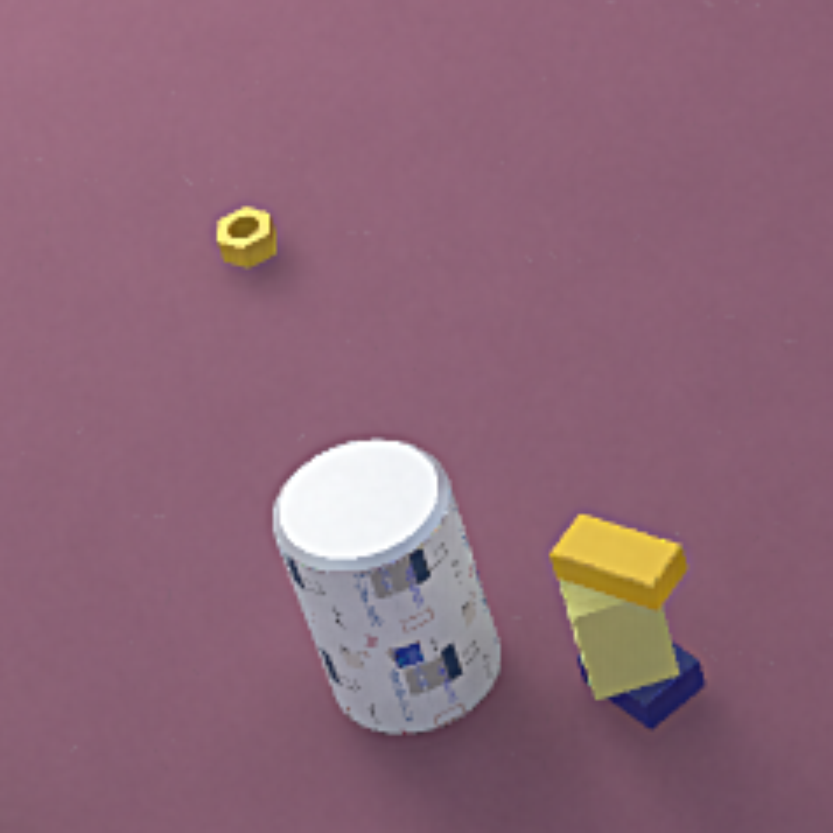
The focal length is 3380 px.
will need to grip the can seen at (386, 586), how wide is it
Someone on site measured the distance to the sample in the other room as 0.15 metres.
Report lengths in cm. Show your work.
Distance ≈ 138.5 cm
Edges: (305, 615), (471, 559)
Size in pixels = √((471 - 305)² + (615 - 559)²) = 175 px
Physical size = distance × size in pixels / focal length = 138.5 × 175 / 3380 = 7.2 cm
